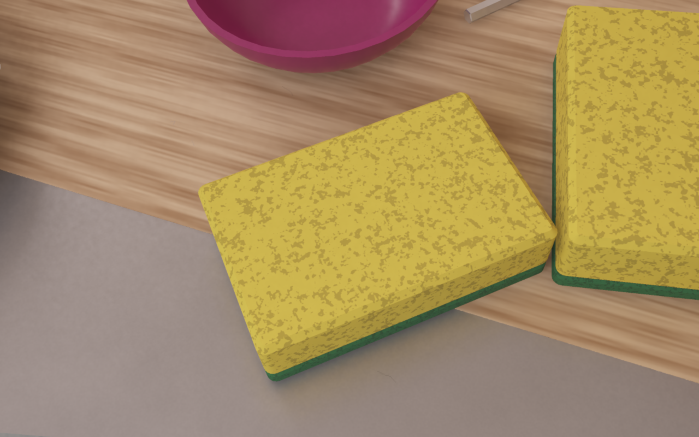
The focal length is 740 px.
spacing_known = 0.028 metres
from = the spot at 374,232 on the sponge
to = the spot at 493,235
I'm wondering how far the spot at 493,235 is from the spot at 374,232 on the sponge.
0.028 metres
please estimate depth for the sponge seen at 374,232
0.176 metres
